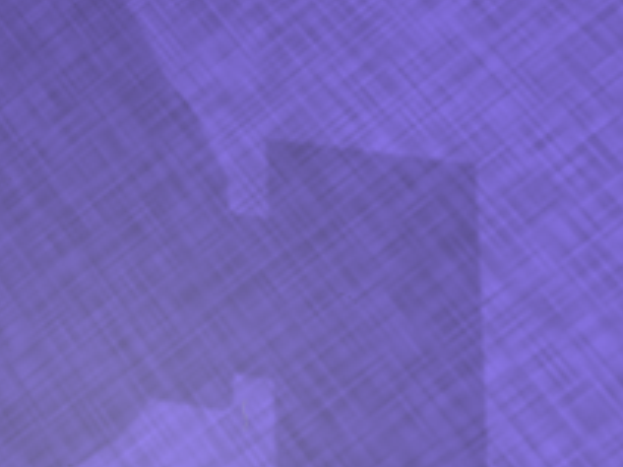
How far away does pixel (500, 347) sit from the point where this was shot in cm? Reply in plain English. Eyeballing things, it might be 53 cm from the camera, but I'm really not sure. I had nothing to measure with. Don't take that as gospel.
I'd say 18 cm.
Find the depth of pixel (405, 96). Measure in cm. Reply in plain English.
The camera is 19 cm from pixel (405, 96).
